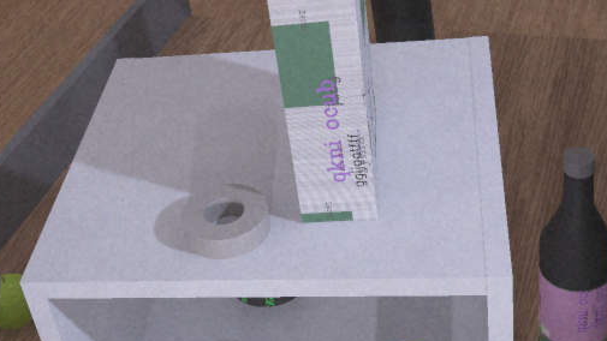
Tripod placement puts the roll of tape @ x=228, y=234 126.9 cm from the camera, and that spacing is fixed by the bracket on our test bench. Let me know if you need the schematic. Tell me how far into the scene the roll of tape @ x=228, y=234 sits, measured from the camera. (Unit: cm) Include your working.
Depth = 126.9 cm (given)
Answer: 126.9 cm
